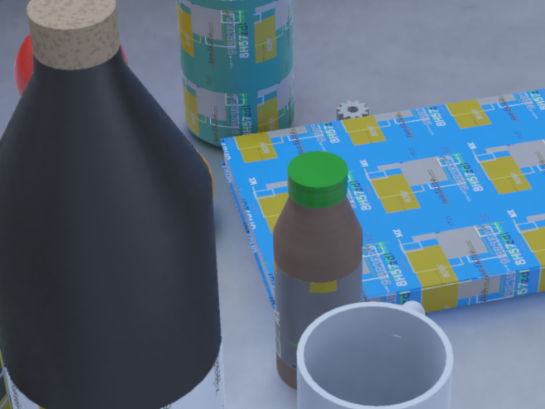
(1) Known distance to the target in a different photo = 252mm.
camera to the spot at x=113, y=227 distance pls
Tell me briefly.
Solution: About 508mm from the camera.
